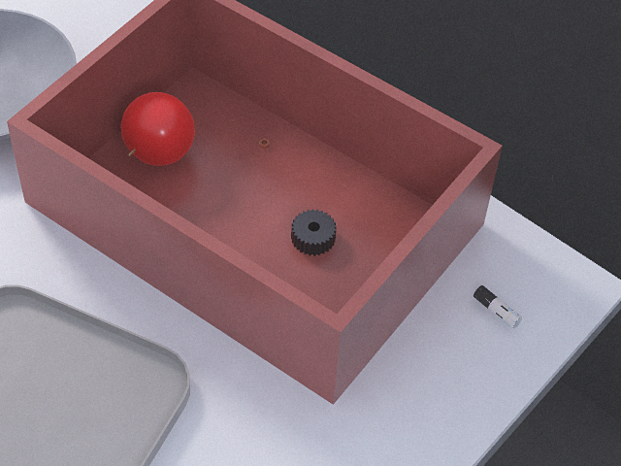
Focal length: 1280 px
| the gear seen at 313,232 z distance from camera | 1248 mm. |
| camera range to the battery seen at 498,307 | 1213 mm. |
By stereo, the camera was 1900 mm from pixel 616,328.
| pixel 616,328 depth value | 1900 mm. |
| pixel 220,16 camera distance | 1339 mm. |
